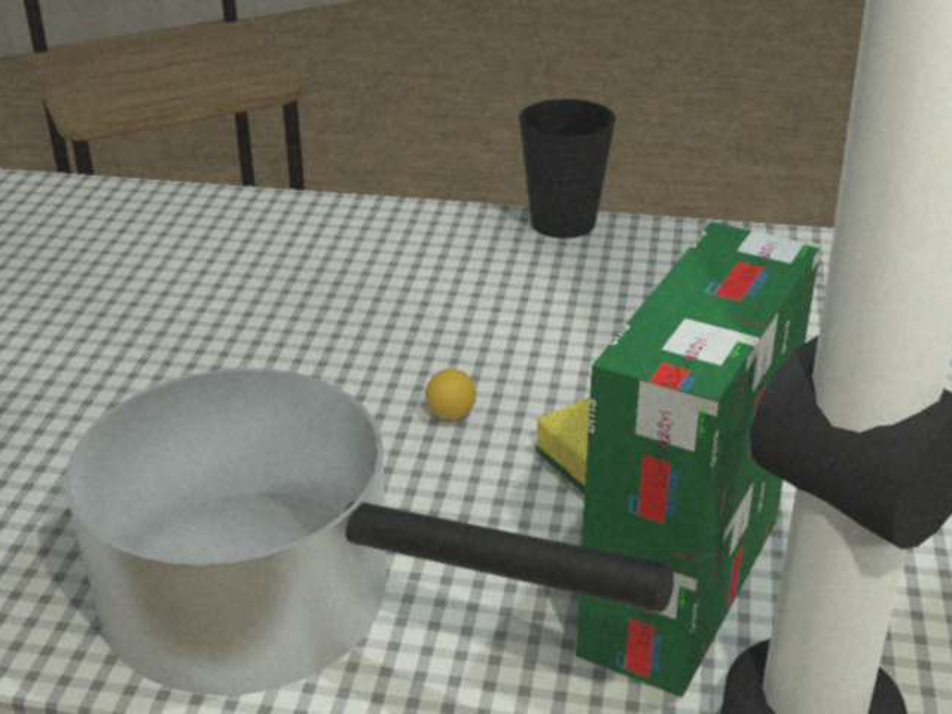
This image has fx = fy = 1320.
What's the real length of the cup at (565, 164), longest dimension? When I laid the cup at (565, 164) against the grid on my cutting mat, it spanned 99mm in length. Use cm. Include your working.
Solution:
Actual size ≈ 9.9 cm (as stated)
So the length is 9.9 cm.
